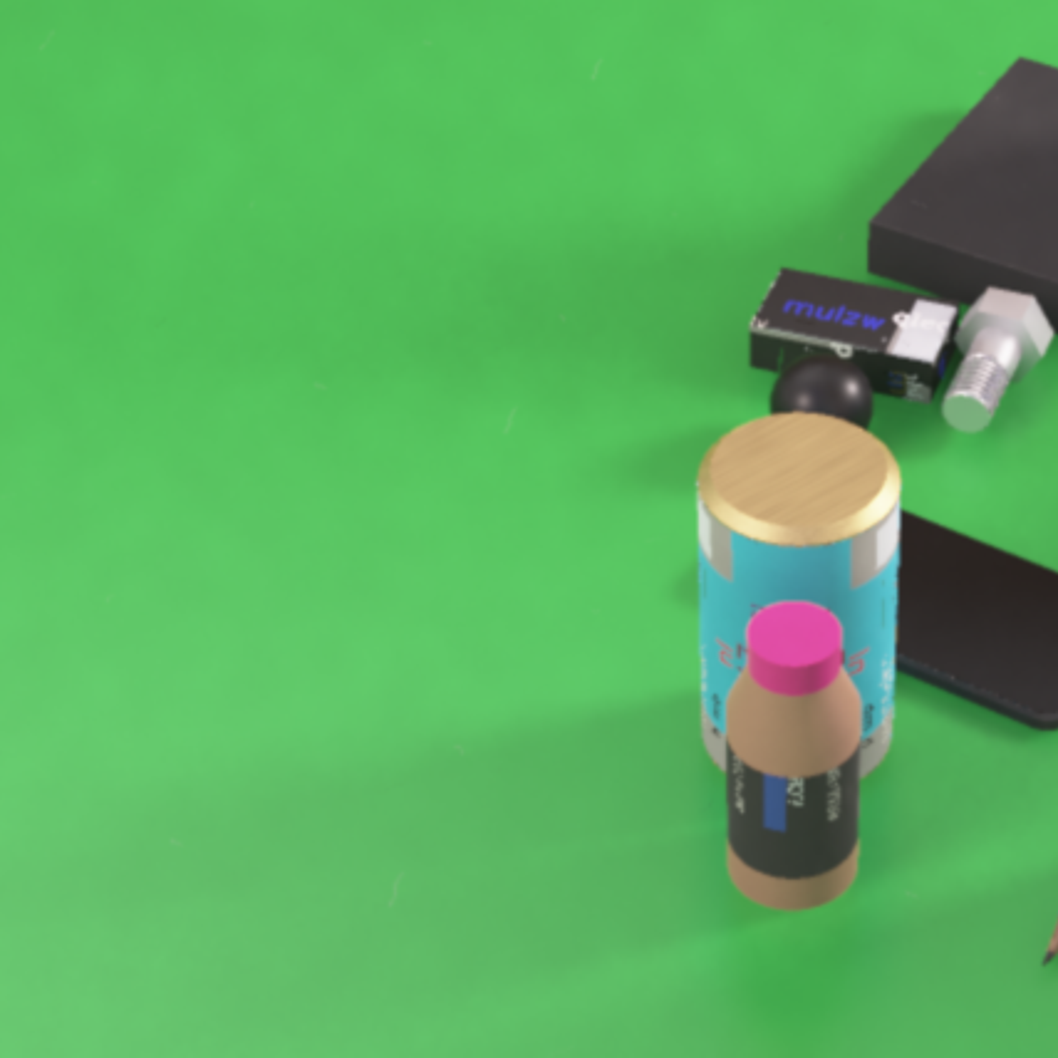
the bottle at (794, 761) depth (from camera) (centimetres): 108
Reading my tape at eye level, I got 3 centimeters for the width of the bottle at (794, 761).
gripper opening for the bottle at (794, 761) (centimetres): 3
